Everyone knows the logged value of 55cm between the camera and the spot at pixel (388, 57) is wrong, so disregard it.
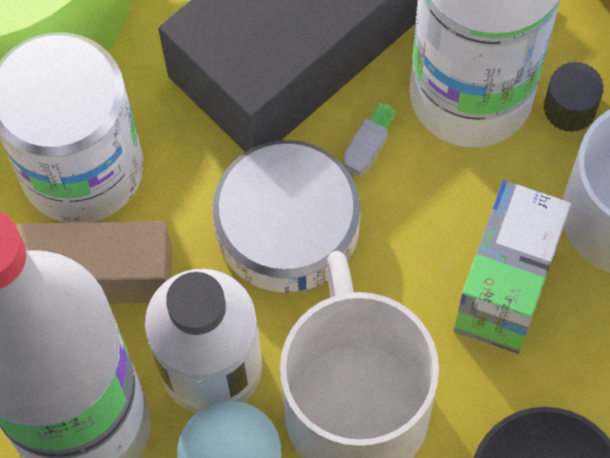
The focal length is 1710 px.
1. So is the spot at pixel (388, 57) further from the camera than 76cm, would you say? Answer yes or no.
Yes
